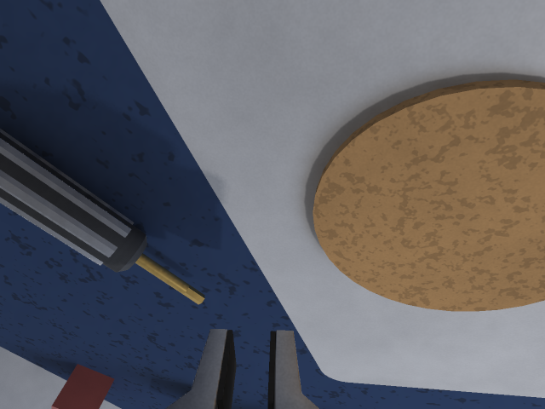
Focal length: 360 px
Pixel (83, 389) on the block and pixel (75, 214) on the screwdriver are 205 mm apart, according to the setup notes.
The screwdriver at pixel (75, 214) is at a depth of 111 mm.
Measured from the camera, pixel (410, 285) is 112 mm away.
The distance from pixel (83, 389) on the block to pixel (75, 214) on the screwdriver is 205 mm.
